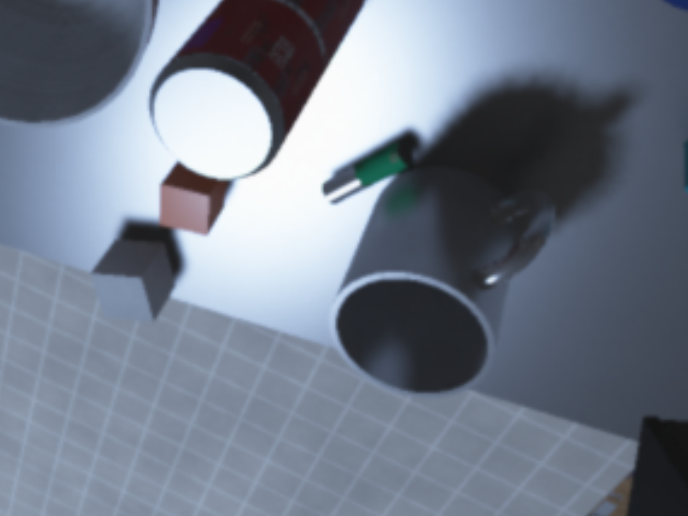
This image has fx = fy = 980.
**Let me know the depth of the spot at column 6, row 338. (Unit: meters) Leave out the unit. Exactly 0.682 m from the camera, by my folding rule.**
0.682

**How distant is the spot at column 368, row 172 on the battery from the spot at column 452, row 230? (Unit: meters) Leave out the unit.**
0.059

